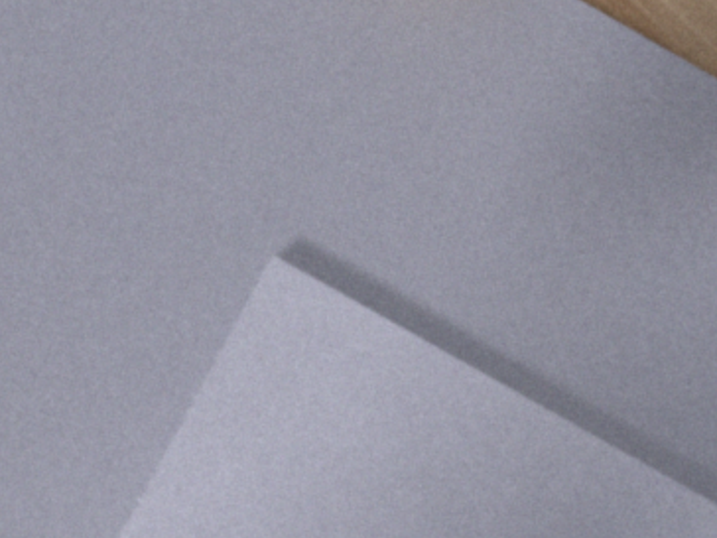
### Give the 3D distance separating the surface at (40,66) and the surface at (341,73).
4.9 centimeters

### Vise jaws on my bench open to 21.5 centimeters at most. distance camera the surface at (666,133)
20.7 centimeters

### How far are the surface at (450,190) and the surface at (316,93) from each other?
2.8 centimeters

